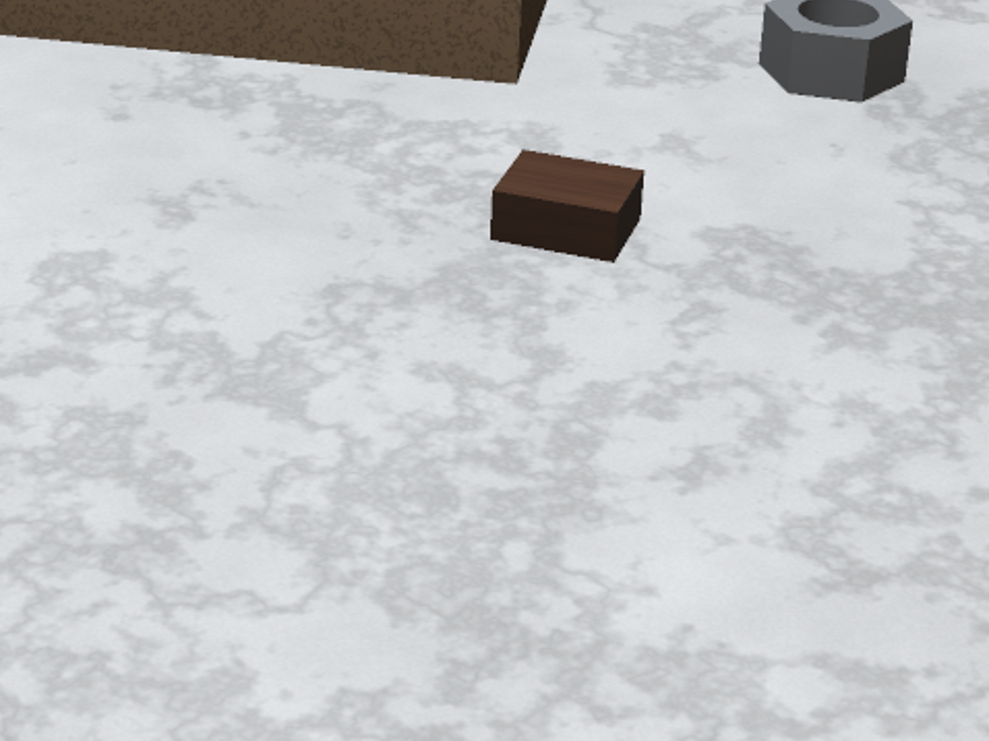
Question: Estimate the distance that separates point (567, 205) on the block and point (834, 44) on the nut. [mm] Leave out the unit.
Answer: 111

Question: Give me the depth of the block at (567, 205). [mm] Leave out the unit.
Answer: 506

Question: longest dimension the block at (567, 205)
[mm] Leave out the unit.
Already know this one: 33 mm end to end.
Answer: 33

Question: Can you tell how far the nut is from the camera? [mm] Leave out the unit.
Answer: 586

